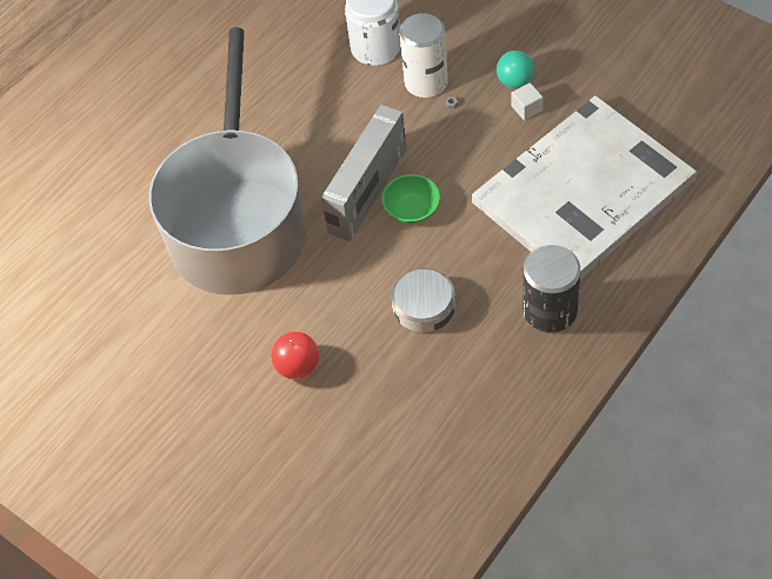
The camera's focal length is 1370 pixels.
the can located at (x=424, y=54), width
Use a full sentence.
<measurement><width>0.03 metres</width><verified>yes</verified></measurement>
For the can located at (x=424, y=54), the width is 0.03 metres.
